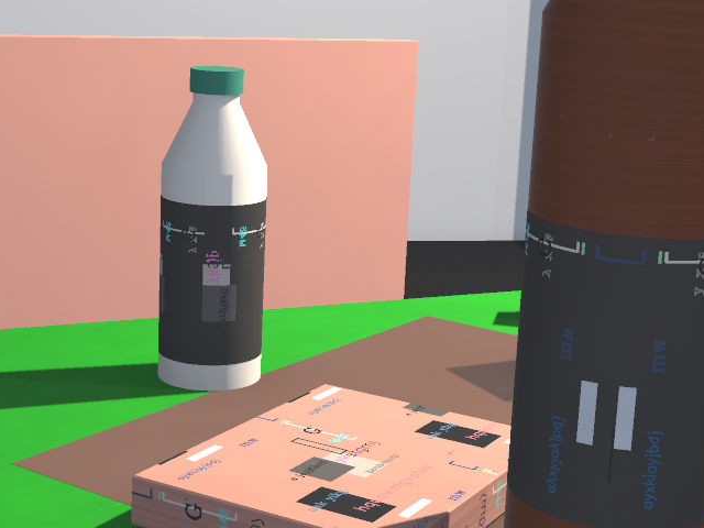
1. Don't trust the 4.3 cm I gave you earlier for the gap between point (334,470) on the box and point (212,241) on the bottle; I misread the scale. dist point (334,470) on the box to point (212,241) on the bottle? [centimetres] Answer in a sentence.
The vector from point (334,470) on the box to point (212,241) on the bottle has a length of 19.9 cm.
